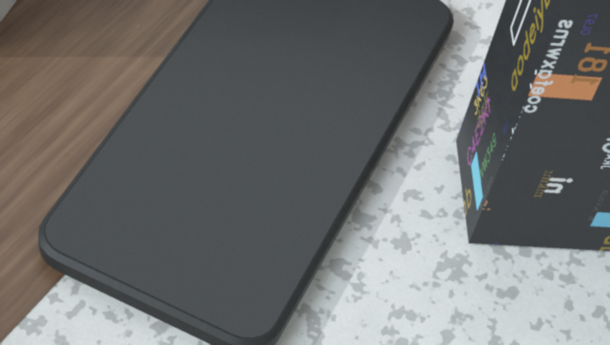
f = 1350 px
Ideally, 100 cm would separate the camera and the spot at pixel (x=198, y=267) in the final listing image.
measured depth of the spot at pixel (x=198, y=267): 36.9 cm
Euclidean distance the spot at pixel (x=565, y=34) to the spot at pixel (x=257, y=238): 10.5 cm
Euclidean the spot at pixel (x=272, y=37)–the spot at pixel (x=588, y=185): 11.2 cm
